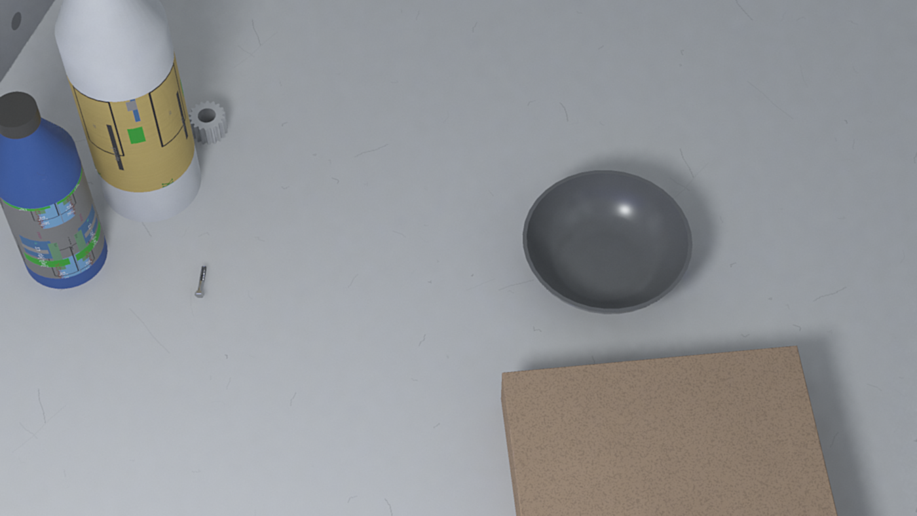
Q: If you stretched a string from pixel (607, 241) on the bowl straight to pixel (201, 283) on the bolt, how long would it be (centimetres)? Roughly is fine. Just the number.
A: 30
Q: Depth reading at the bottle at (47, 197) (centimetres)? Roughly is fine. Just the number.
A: 119
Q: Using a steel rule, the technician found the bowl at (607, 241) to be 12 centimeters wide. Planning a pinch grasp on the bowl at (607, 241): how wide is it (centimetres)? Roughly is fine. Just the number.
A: 12
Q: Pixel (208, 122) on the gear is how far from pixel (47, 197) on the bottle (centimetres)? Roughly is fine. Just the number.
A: 18
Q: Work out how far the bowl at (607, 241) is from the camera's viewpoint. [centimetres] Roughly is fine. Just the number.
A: 126
